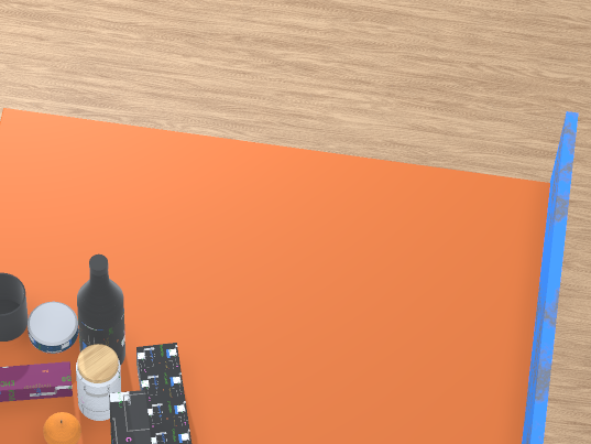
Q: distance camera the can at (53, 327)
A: 4.44 meters
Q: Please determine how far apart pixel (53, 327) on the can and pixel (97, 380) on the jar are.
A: 0.21 meters
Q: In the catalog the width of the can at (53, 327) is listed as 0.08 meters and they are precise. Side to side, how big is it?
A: 0.08 meters
